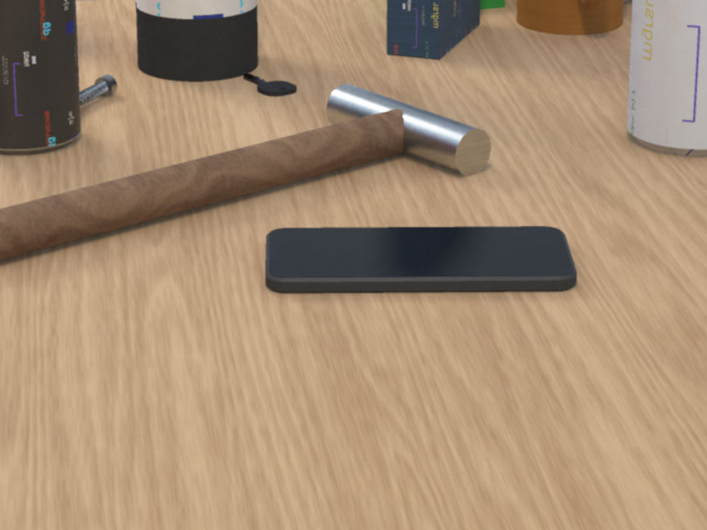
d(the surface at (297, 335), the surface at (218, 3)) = 0.414 m.
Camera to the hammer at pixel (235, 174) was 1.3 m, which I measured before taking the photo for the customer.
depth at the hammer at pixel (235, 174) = 1.3 m.
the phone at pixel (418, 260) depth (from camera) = 1.205 m.
